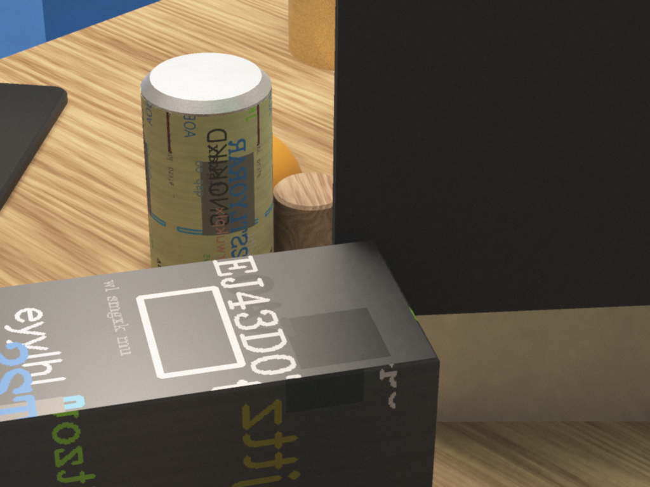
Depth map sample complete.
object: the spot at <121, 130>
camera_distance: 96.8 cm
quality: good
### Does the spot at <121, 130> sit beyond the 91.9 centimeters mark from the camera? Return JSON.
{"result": true}

